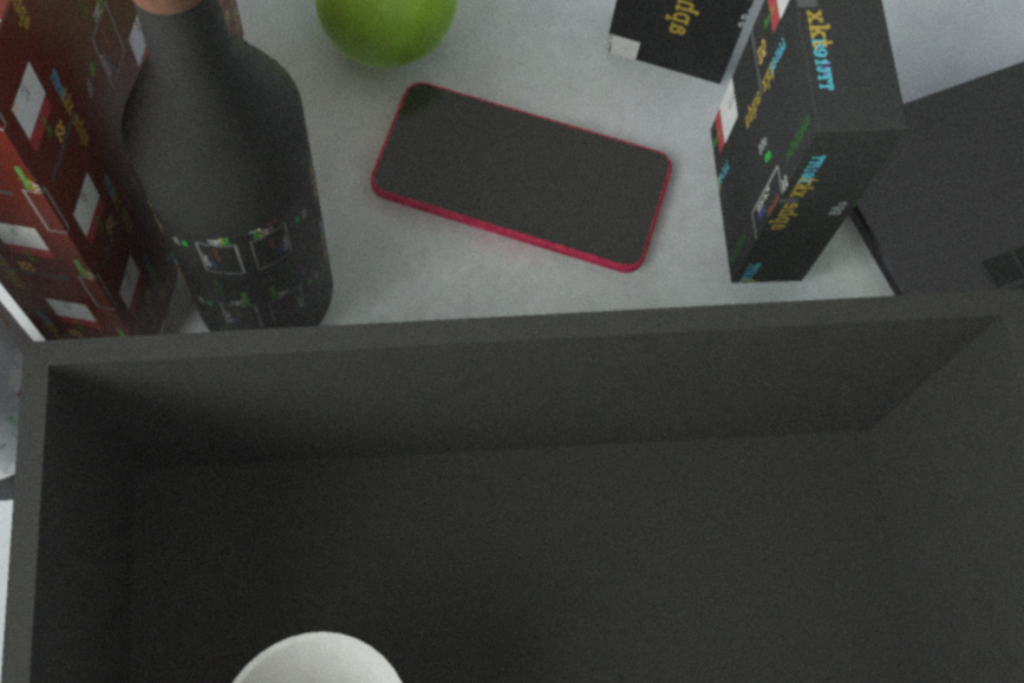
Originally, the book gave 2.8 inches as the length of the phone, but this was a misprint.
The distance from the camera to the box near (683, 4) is 27.4 inches.
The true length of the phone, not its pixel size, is 6.2 inches.
